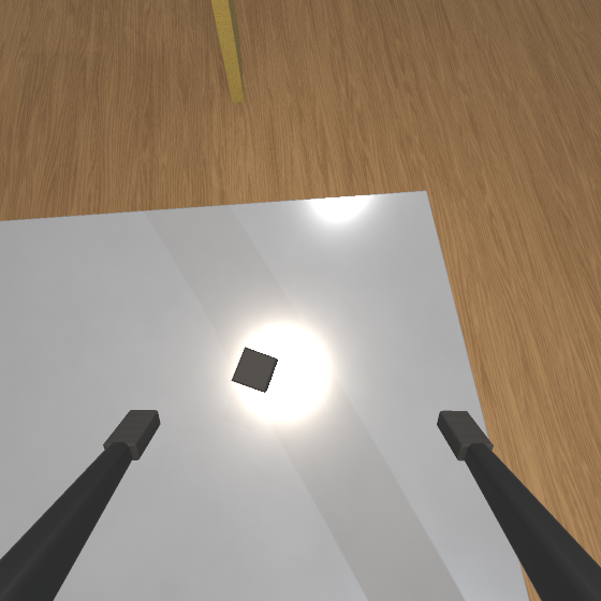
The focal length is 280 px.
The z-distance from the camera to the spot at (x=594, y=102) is 1583 mm.
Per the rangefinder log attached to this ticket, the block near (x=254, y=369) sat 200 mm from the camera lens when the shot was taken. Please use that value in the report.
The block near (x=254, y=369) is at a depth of 200 mm.
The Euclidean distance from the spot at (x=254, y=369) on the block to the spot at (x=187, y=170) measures 1419 mm.
